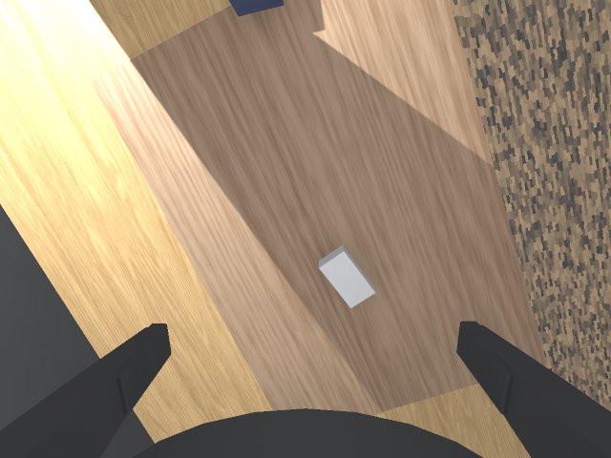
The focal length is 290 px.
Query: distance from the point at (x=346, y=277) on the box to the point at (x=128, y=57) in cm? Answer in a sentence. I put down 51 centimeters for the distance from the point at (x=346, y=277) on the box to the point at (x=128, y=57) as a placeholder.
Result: I'd say 38.6 centimeters.
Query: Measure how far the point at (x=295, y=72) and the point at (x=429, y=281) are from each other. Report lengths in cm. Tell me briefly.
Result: Looks like 32.8 centimeters.
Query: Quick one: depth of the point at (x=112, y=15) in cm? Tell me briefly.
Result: Approximately 34.6 centimeters.
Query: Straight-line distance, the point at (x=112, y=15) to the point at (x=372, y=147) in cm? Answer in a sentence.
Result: I'd say 34.9 centimeters.
